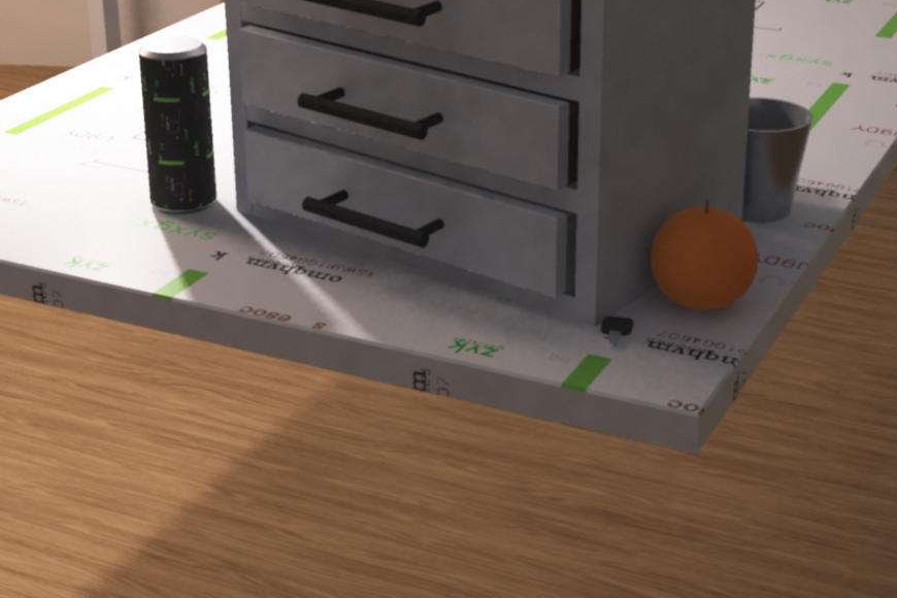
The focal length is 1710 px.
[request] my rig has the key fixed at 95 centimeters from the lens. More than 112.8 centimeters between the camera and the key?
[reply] No
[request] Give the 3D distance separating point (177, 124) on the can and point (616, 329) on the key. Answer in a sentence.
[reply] The Euclidean distance from point (177, 124) on the can to point (616, 329) on the key measures 32 centimeters.
